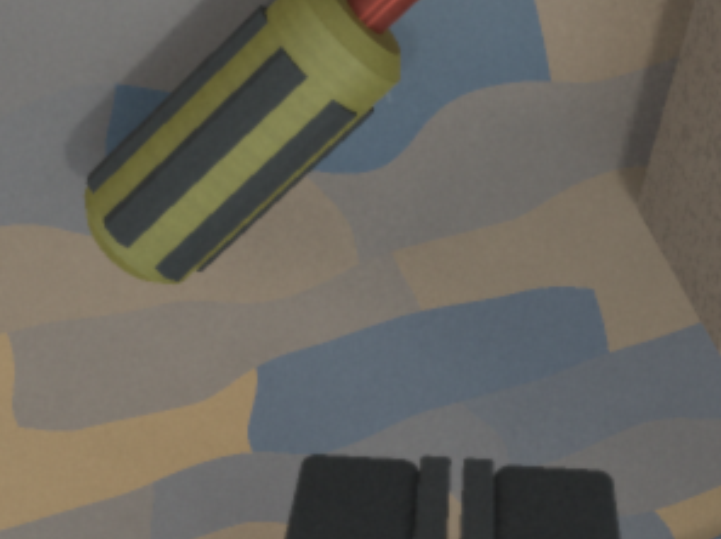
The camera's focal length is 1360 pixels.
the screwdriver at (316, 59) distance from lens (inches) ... 7.8
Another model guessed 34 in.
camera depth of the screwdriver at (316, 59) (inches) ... 7.8
